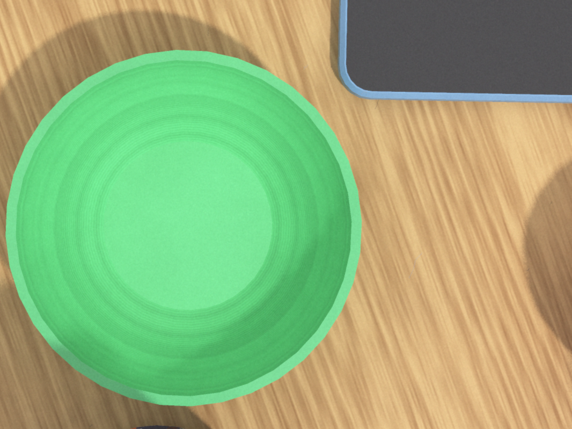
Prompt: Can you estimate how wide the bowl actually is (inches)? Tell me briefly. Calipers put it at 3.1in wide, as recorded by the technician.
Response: 3.1in

